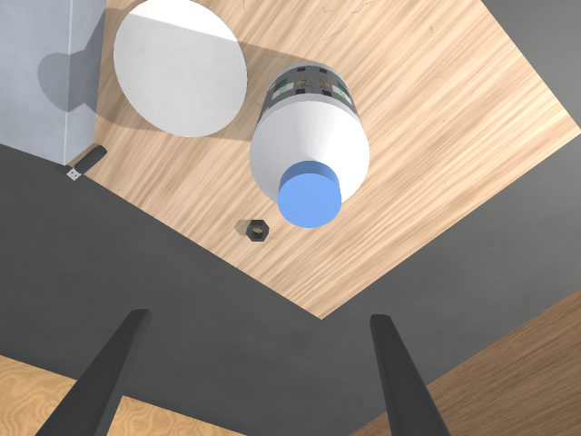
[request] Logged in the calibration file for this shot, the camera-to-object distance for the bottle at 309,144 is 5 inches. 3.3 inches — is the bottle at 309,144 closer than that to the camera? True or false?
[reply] False
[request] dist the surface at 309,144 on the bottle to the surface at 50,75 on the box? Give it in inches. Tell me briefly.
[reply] Straight line: 5.2 inches.
